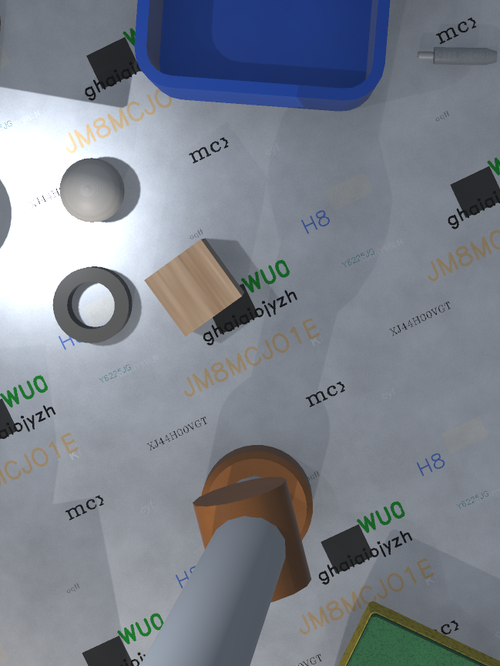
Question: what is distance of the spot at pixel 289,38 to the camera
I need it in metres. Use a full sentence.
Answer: The spot at pixel 289,38 is at a depth of 0.892 m.

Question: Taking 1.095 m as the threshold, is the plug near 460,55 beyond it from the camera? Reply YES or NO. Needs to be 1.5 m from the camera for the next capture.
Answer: NO.

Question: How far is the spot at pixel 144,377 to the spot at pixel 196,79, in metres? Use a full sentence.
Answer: From the spot at pixel 144,377 to the spot at pixel 196,79 it is 0.215 m.

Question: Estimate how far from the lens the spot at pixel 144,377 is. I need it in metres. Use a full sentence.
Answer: The camera is separated from the spot at pixel 144,377 by 0.918 m.

